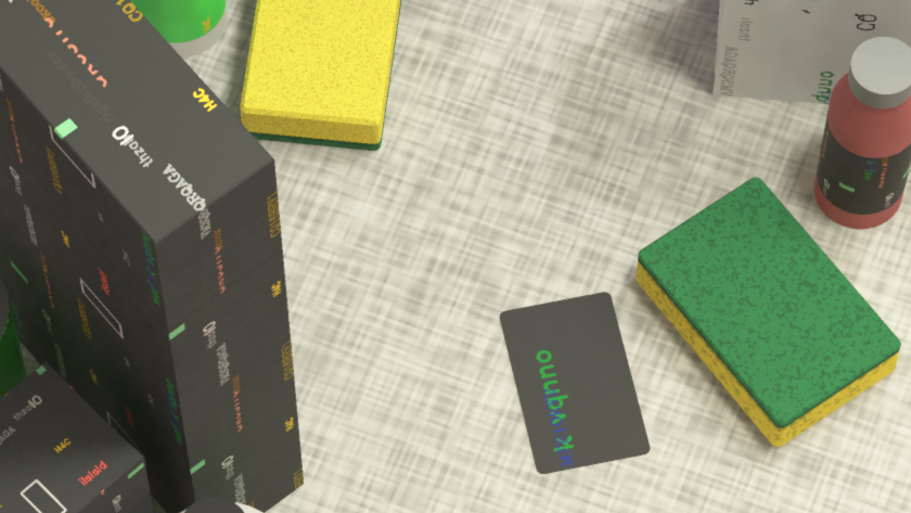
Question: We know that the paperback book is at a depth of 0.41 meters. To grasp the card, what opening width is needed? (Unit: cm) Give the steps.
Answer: Depth ≈ 173.3 cm
Edges: (518, 396), (629, 369)
Apparent size = √((629 - 518)² + (396 - 369)²) = 114 px
Focal length ≈ 3700 px
Physical size = depth · apparent size / focal length = 173.3 · 114 / 3700 = 5.3 cm
